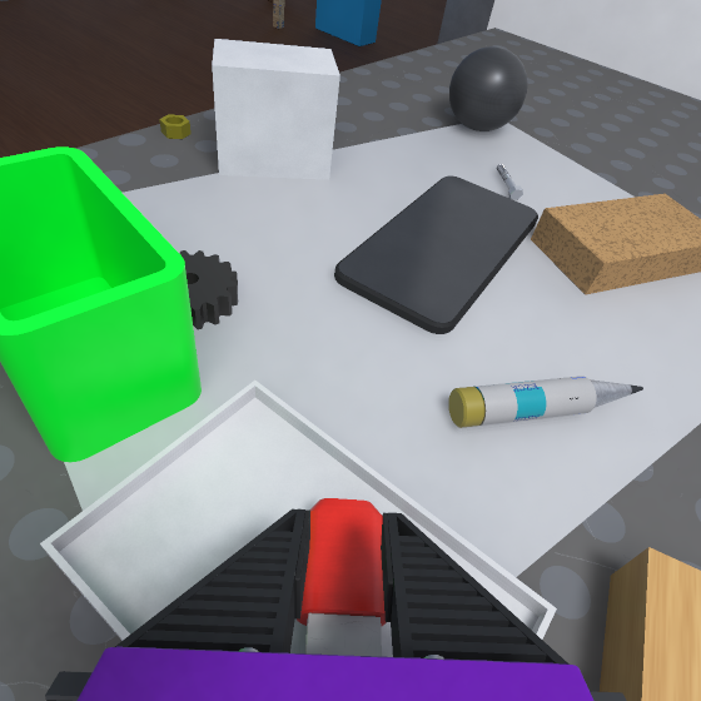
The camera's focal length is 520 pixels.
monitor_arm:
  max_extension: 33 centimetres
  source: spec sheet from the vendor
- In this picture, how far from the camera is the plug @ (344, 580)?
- roughly 16.7 centimetres
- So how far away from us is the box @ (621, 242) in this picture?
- roughly 32.2 centimetres
